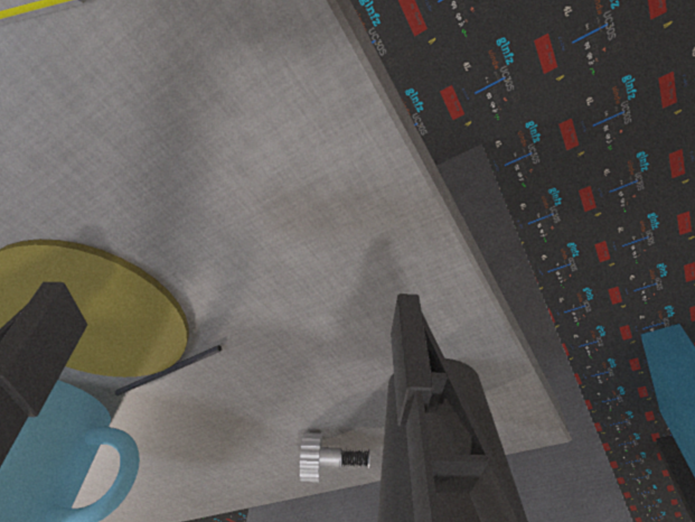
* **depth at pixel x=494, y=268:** 79 cm.
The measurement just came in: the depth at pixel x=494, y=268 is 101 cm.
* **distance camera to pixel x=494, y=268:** 101 cm.
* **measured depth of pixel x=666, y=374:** 178 cm.
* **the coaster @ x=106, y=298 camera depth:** 26 cm.
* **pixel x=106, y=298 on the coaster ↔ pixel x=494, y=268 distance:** 89 cm.
